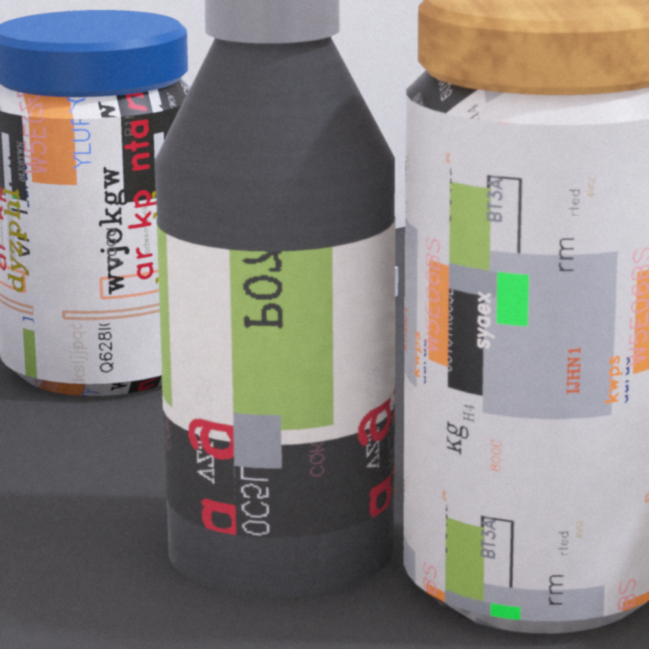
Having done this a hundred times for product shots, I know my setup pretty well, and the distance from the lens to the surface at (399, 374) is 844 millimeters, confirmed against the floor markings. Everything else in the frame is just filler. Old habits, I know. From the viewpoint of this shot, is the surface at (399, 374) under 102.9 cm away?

yes

